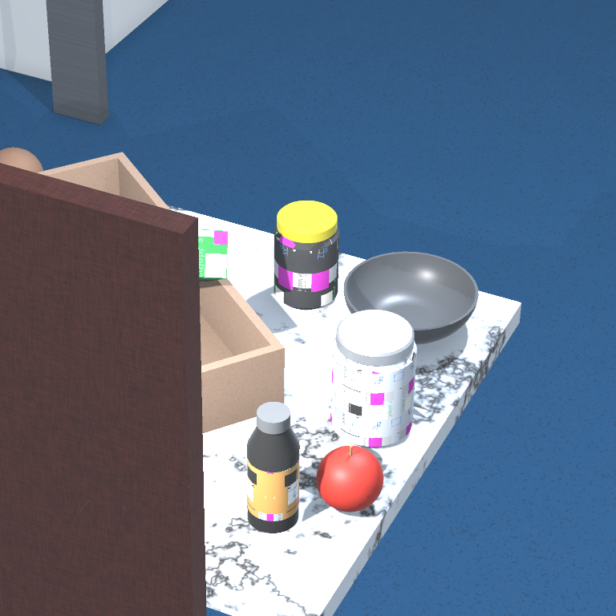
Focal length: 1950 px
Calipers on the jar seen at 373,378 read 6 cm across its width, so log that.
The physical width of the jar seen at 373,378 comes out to 6 cm.
